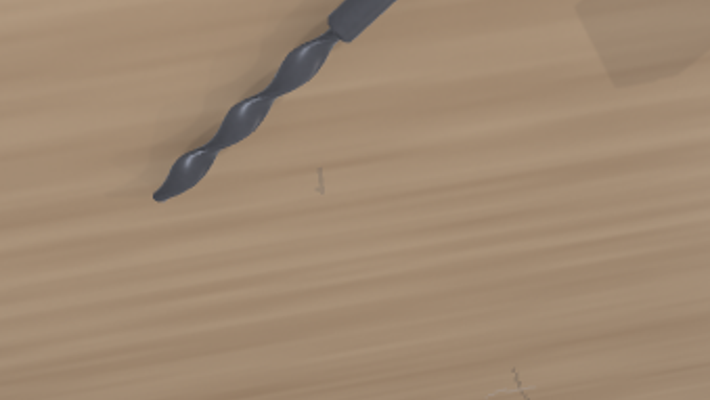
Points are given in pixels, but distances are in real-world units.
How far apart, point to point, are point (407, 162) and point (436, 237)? 16 mm
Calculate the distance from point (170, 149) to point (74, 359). 45 mm
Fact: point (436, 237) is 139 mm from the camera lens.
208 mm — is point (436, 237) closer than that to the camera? yes
